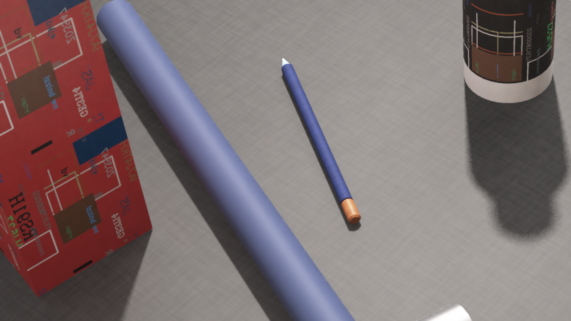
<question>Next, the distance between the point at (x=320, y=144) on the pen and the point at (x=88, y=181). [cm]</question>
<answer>The 3D distance between the point at (x=320, y=144) on the pen and the point at (x=88, y=181) comes to 13.7 cm.</answer>
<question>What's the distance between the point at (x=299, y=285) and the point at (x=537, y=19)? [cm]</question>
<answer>From the point at (x=299, y=285) to the point at (x=537, y=19) it is 19.7 cm.</answer>
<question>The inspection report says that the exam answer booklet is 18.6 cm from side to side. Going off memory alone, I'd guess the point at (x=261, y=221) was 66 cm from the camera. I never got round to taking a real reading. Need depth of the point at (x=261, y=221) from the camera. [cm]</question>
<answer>Measured from the camera, the point at (x=261, y=221) is 66.2 cm away.</answer>
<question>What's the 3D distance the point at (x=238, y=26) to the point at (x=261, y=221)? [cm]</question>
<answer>The direct distance between the point at (x=238, y=26) and the point at (x=261, y=221) works out to 18.7 cm.</answer>
